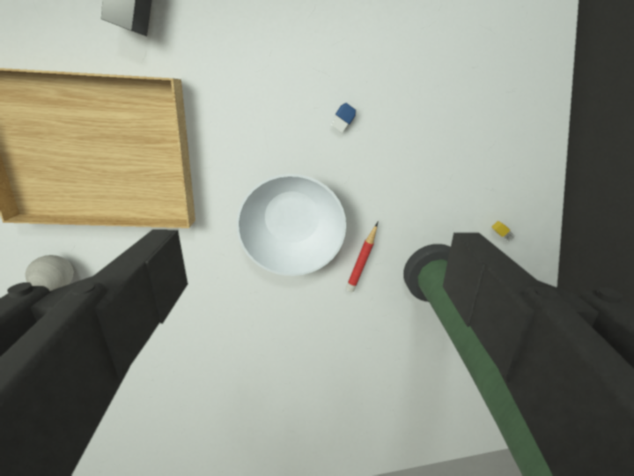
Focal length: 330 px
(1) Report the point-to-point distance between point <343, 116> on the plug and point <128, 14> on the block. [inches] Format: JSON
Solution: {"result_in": 9.4}
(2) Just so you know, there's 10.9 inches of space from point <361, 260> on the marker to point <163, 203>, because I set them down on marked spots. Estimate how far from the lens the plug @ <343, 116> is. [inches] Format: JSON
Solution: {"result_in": 15.4}
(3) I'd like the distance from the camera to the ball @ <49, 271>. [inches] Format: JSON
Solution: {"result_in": 16.5}
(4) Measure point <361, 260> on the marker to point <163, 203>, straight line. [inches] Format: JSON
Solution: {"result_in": 10.9}
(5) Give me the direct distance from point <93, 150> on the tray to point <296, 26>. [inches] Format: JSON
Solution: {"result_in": 11}
